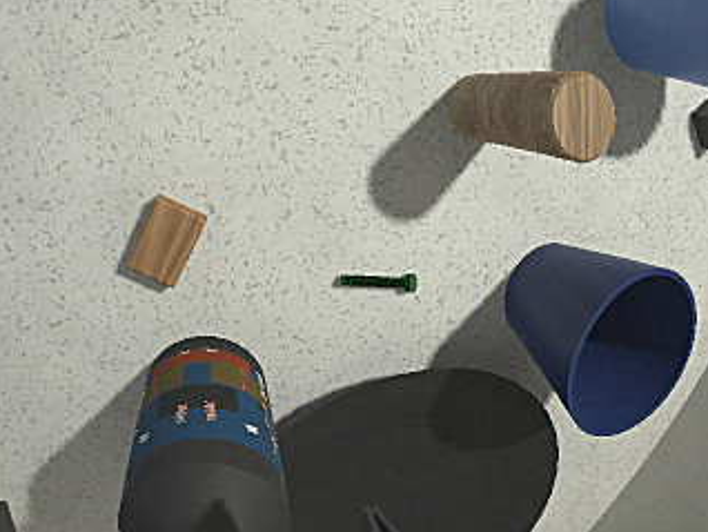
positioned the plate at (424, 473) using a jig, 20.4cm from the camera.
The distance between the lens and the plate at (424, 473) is 20.4cm.
